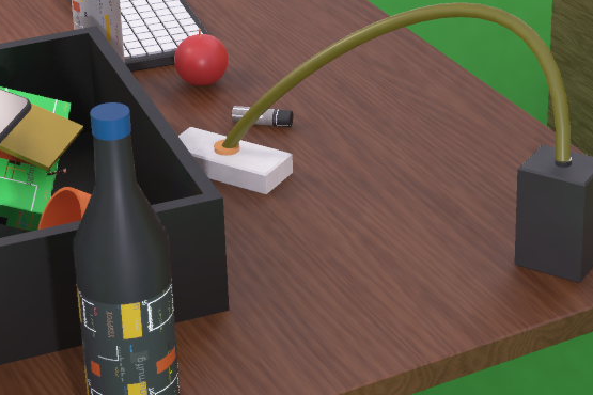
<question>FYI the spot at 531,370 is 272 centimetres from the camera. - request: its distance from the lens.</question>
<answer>272 centimetres</answer>
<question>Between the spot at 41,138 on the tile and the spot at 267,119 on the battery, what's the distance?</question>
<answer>Roughly 29 centimetres</answer>
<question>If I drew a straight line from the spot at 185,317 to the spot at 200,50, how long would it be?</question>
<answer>Roughly 45 centimetres</answer>
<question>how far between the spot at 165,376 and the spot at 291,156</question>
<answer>Roughly 44 centimetres</answer>
